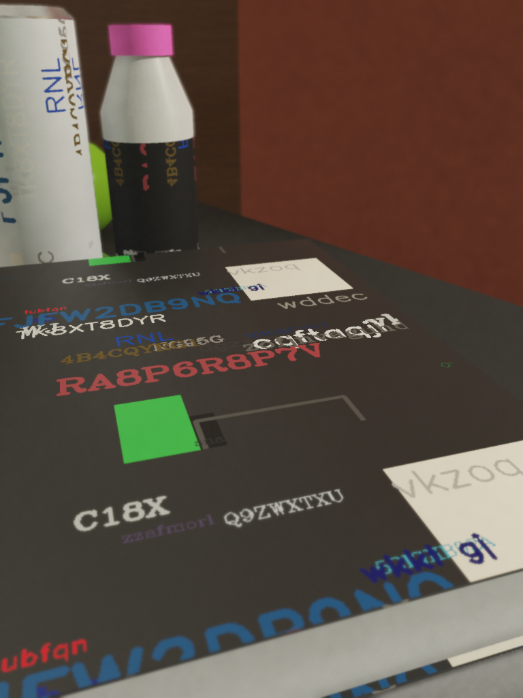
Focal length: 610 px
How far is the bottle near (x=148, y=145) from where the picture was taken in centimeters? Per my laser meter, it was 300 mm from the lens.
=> 30 cm
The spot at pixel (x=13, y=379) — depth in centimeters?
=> 19 cm
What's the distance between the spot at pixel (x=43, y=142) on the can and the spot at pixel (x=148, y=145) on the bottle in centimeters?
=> 5 cm
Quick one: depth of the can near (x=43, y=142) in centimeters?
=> 27.7 cm
